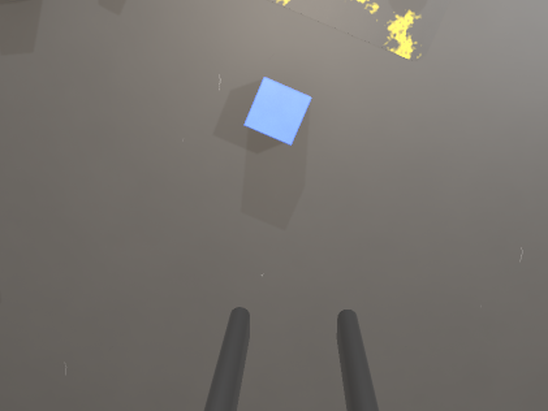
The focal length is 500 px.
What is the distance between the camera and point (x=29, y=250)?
Roughly 45.4 centimeters.
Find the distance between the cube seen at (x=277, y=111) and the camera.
Roughly 37.2 centimeters.
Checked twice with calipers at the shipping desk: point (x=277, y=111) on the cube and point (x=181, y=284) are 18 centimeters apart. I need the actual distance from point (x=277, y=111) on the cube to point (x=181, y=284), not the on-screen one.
18 centimeters.
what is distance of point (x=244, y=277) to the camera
Roughly 43.9 centimeters.
